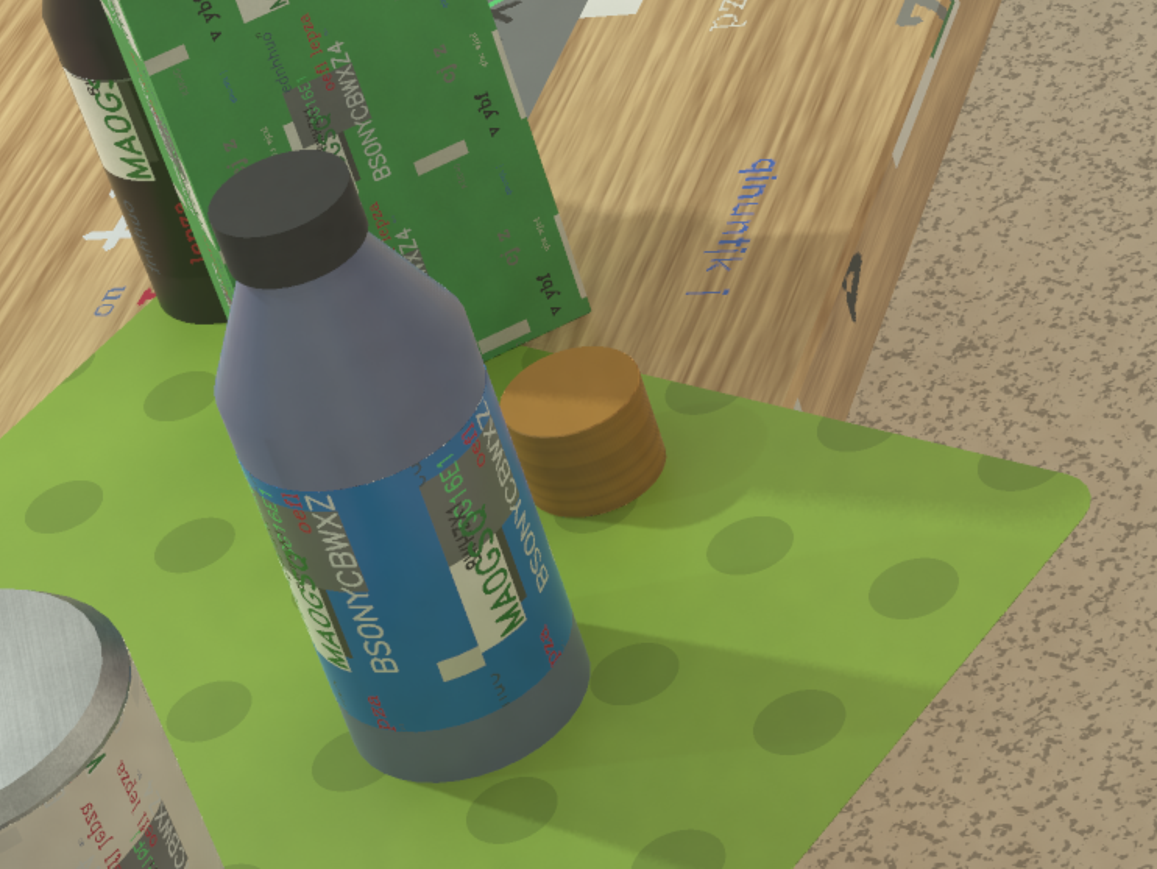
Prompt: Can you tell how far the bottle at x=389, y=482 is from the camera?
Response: 0.837 m.

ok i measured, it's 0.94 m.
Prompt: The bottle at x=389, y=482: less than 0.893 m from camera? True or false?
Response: False.

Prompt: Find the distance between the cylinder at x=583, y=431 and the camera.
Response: 1.047 m.

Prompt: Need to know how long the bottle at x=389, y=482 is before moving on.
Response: 0.162 m.

